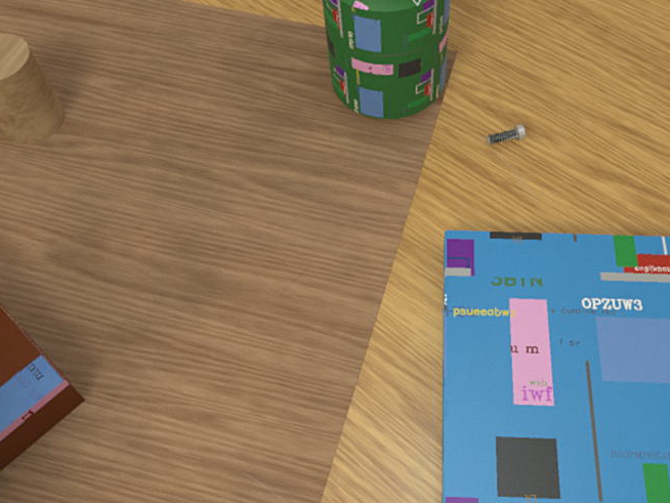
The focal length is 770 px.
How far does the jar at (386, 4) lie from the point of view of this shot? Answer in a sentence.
The camera is separated from the jar at (386, 4) by 0.385 meters.

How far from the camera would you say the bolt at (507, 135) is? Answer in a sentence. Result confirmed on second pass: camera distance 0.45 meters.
Along the camera's viewing axis, the bolt at (507, 135) is 0.45 meters out.

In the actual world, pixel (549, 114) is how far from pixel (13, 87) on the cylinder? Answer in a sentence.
Measured point to point, pixel (13, 87) on the cylinder and pixel (549, 114) are 0.311 meters apart.

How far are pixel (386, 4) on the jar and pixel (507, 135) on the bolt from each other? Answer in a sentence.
From pixel (386, 4) on the jar to pixel (507, 135) on the bolt it is 0.113 meters.

